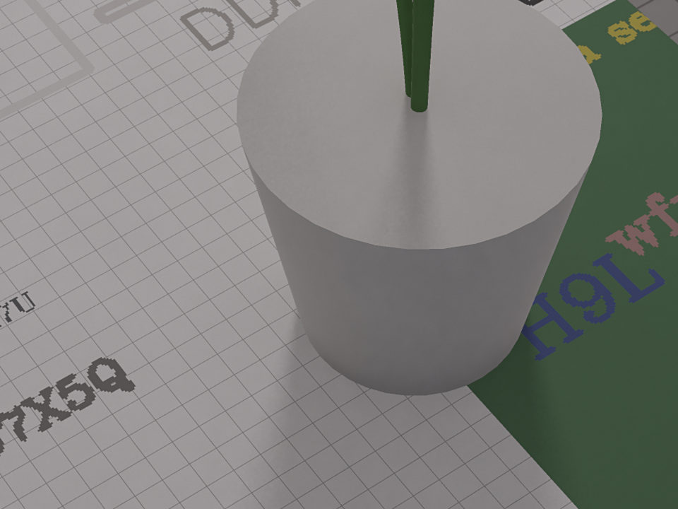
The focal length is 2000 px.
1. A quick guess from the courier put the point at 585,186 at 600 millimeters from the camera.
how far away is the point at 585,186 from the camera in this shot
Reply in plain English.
Relative to the camera, the point at 585,186 sits at a depth of 569 millimeters.
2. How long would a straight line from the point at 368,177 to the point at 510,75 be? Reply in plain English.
The direct distance between the point at 368,177 and the point at 510,75 works out to 48 millimeters.
